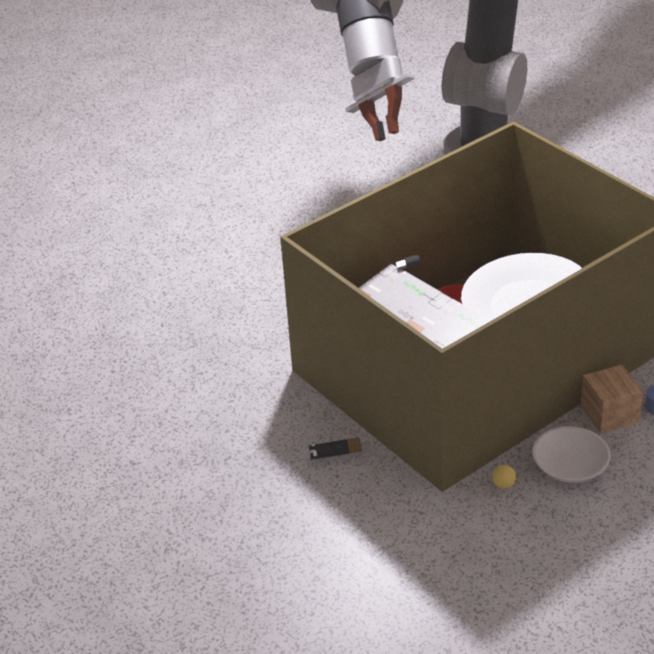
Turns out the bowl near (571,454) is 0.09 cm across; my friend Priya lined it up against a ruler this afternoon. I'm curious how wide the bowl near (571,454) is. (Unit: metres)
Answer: Roughly 0.09 metres. The 0.09 cm figure must have the wrong number or unit.
